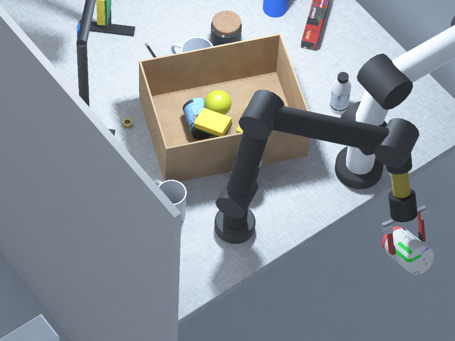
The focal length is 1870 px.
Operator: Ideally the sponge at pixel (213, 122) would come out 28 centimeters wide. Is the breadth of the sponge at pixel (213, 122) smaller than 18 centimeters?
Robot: yes
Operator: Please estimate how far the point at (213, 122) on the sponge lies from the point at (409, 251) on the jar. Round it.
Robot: about 71 centimeters
